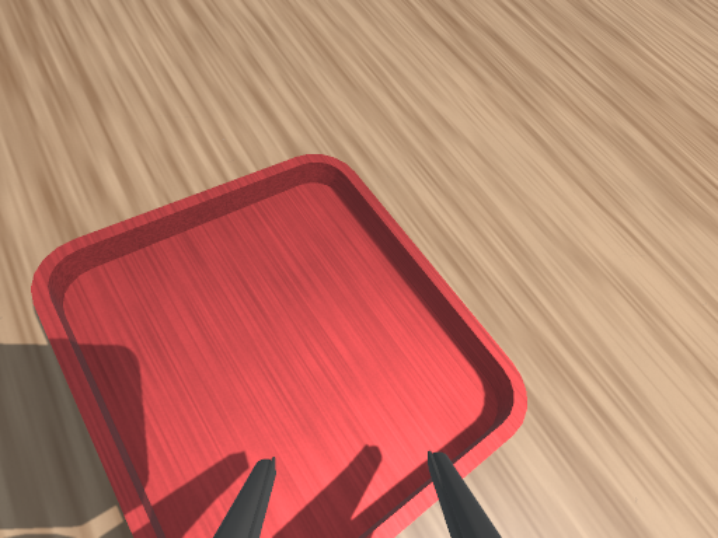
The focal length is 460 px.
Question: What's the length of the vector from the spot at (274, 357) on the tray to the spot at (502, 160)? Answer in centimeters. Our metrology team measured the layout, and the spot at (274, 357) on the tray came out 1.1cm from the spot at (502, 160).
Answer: I think there's been a mix-up: it looks like 15.2cm, not 1.1cm.

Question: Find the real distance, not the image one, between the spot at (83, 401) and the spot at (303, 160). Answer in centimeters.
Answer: Around 11.4cm, point to point.

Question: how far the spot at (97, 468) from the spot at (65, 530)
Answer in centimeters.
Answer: Close to 1.6cm.

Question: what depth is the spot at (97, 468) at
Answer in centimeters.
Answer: Around 13.4cm.

